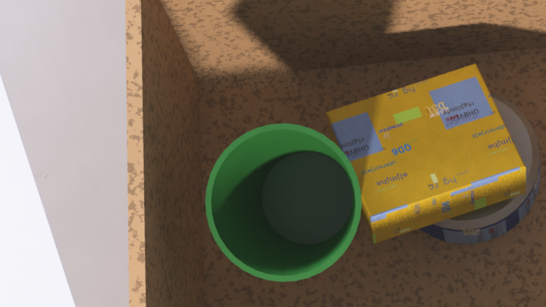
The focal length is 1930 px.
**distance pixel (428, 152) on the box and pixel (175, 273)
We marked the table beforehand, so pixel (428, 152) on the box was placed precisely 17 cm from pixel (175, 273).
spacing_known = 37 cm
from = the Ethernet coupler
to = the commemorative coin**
17 cm

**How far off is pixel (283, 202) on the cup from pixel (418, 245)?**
11.8 cm

